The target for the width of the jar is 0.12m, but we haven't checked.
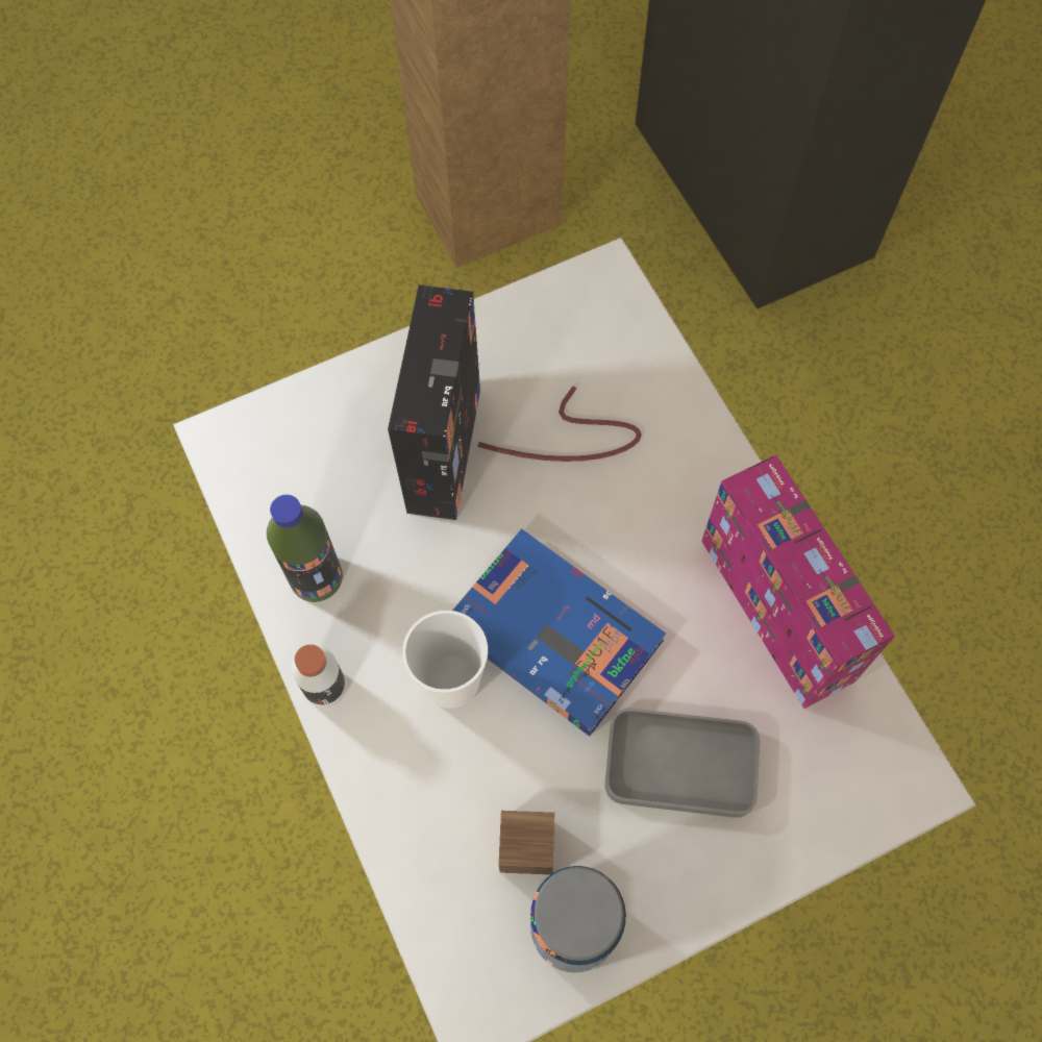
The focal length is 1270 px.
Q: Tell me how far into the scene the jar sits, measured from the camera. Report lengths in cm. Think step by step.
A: Real size ≈ 8.4 cm
Edge pixels: (530, 919), (625, 919)
Size in pixels = 625 − 530 = 95 px
Distance = focal length × real size ÷ size in pixels = 1270 × 8.4 ÷ 95 = 112.3 cm
